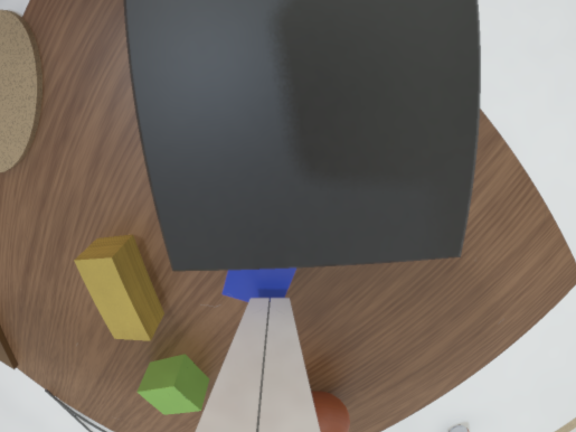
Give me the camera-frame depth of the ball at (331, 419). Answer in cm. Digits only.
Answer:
14.5
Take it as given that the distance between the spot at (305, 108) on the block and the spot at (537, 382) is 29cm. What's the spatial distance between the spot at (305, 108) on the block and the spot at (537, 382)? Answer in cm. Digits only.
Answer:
29
